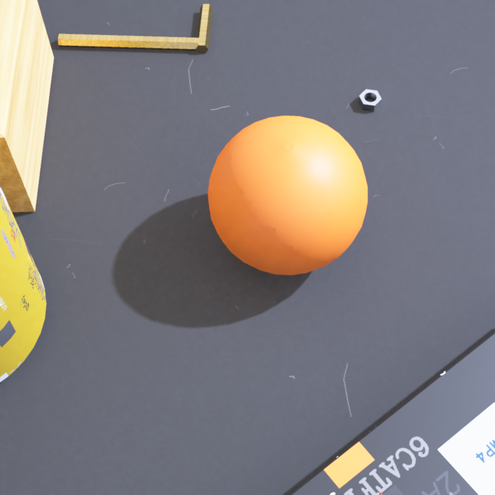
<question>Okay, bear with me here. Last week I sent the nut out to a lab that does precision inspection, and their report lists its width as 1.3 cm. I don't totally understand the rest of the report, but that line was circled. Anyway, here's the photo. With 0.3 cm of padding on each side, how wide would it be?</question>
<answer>1.9 cm</answer>
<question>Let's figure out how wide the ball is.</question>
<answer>7.9 cm</answer>
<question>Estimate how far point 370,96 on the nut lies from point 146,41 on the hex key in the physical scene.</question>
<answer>14.5 cm</answer>
